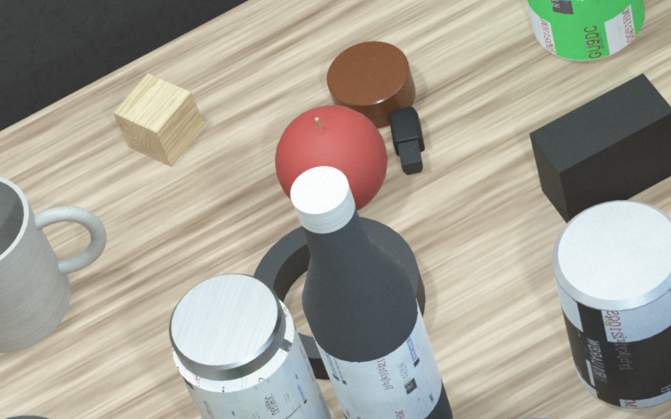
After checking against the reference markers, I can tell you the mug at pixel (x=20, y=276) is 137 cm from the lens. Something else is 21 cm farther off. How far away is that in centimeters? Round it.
158 cm
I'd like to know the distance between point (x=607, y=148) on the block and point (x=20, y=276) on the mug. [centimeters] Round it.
36 cm
